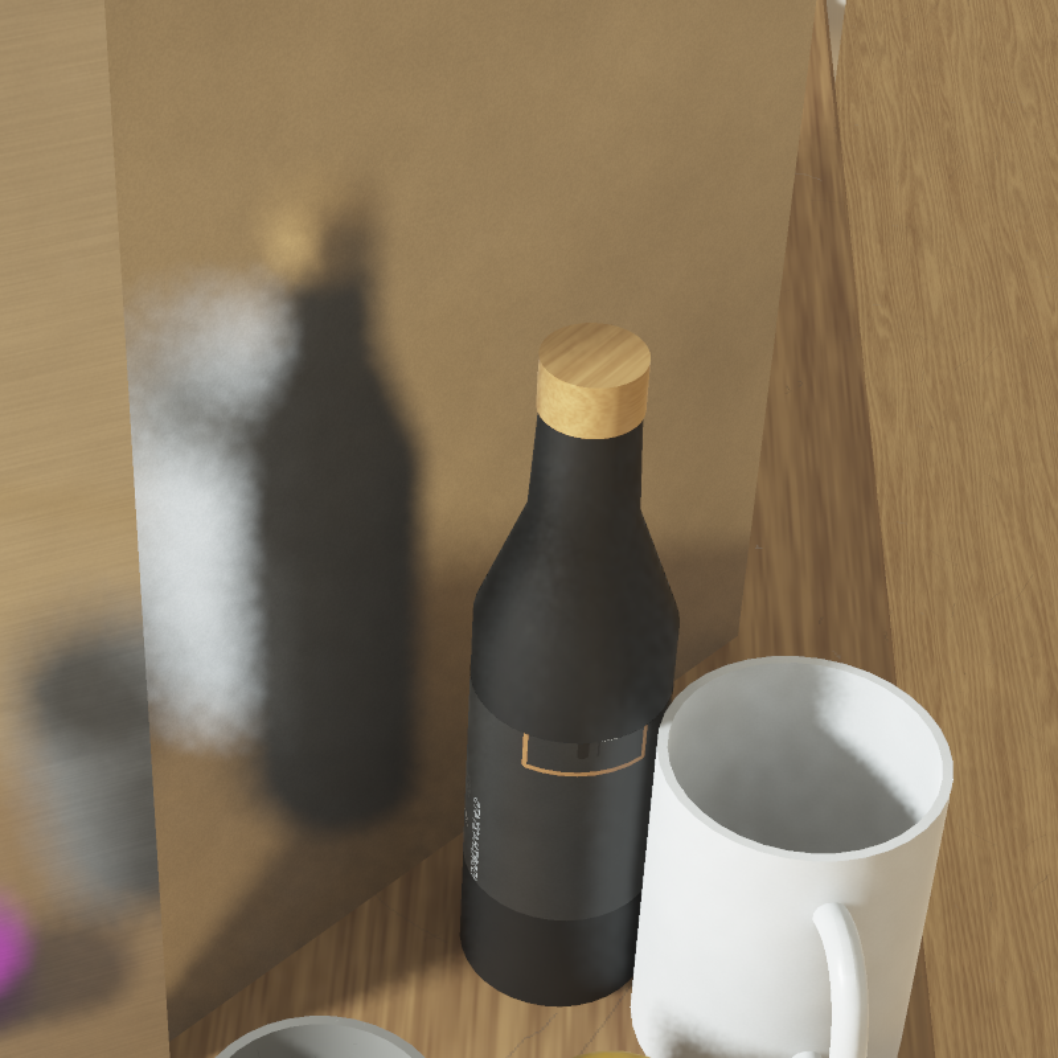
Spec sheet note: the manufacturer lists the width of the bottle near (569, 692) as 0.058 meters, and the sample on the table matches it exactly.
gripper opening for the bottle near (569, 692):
0.058 meters
